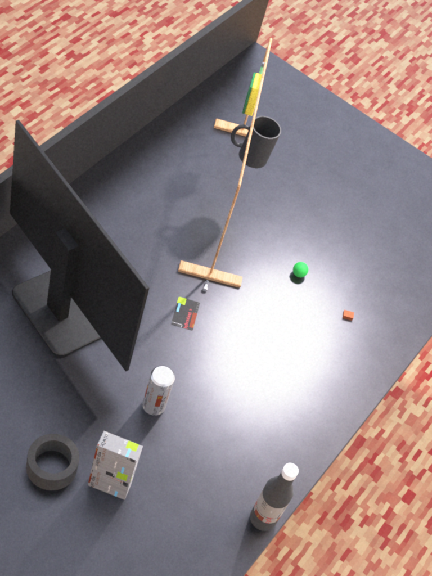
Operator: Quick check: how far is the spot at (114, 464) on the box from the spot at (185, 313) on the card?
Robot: approx 0.53 metres
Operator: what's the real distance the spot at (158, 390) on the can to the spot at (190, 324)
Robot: My estimate is 0.29 metres.
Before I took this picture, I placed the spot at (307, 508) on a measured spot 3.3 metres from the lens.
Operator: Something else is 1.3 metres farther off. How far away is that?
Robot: That comes to 4.6 metres.
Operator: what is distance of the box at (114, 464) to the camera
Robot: 2.07 metres from the camera.
